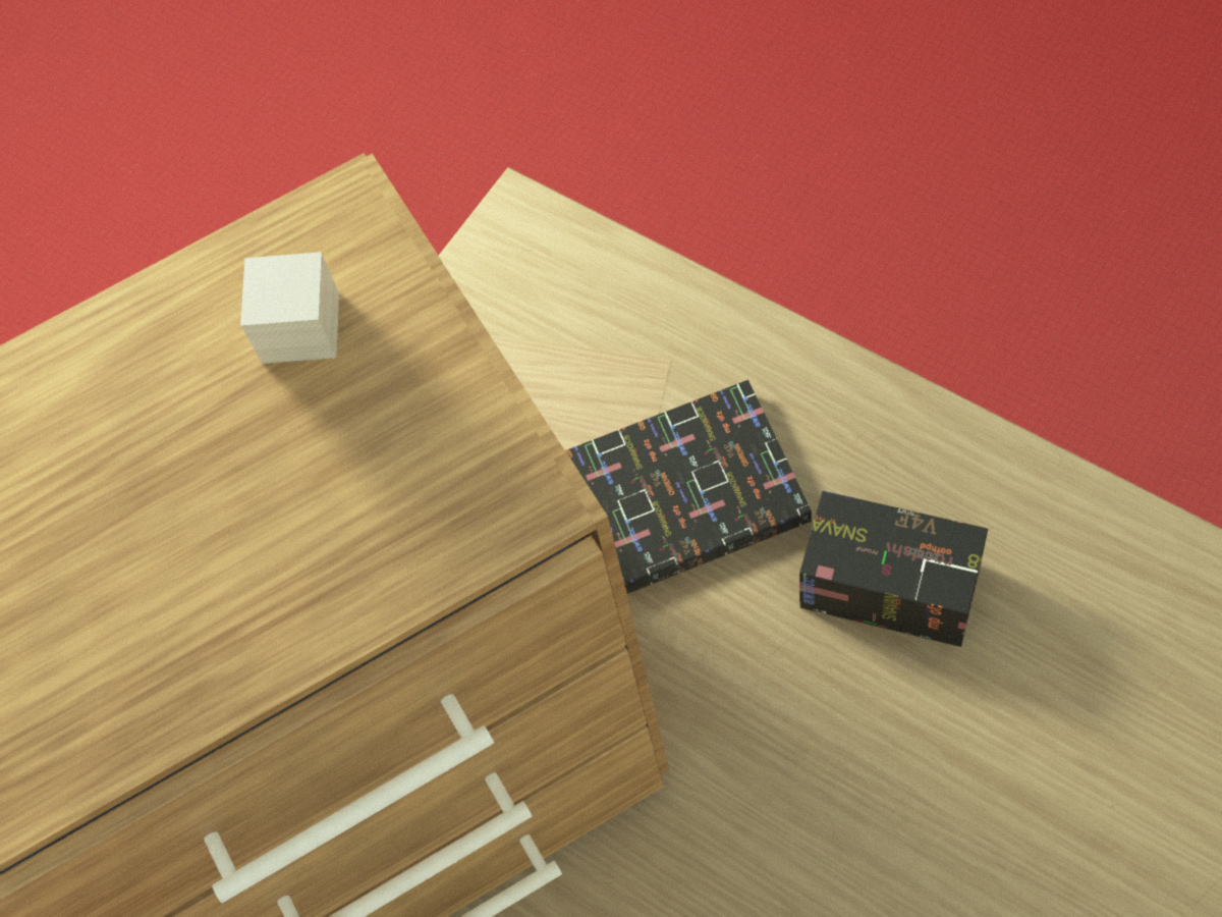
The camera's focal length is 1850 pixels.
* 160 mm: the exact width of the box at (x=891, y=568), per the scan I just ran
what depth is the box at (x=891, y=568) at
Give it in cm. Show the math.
True span = 16.0 cm (given)
Opposite edges: (807, 548), (974, 587)
Span in the image = sqrt((974 - 807)**2 + (587 - 548)**2) = 171 px
Distance from the camera = focal length * true span / span in the image = 1850 * 16.0 / 171 = 173.1 cm
